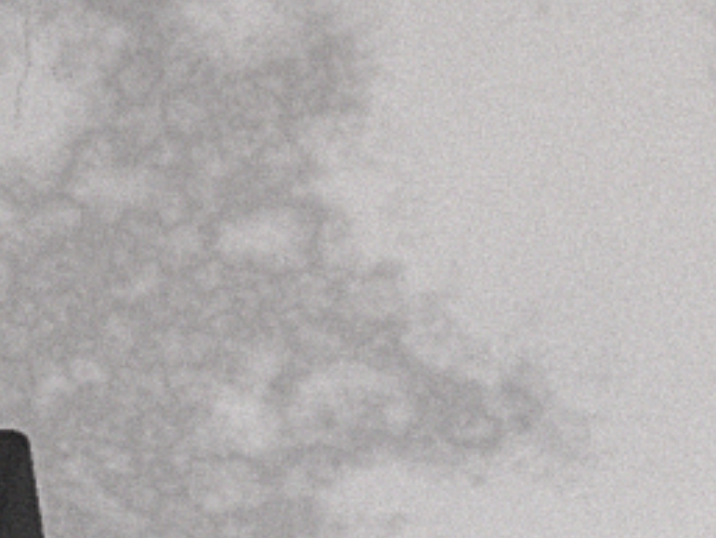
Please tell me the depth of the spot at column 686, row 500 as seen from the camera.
roughly 18.5cm
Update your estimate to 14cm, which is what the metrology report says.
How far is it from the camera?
14cm
